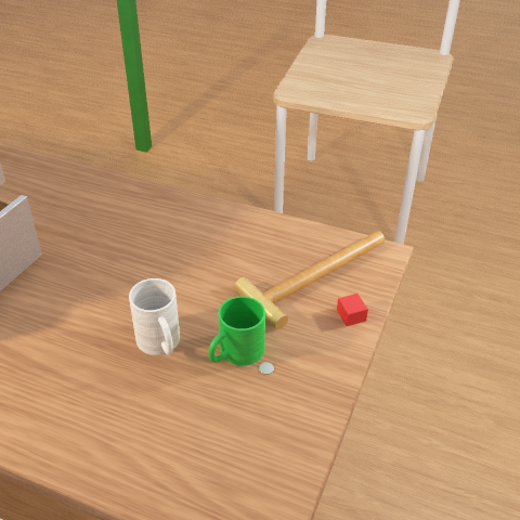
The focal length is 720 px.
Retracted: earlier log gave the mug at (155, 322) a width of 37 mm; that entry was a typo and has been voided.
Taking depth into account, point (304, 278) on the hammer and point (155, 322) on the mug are 281 mm apart.
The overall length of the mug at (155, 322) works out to 120 mm.
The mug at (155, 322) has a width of 67 mm.
